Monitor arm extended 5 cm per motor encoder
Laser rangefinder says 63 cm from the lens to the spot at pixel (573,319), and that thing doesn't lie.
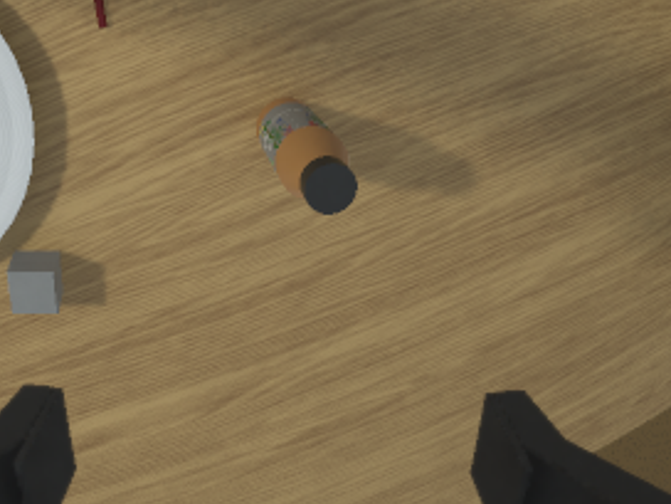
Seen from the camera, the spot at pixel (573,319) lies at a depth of 63 cm.
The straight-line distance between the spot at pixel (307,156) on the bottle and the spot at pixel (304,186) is 2 cm.
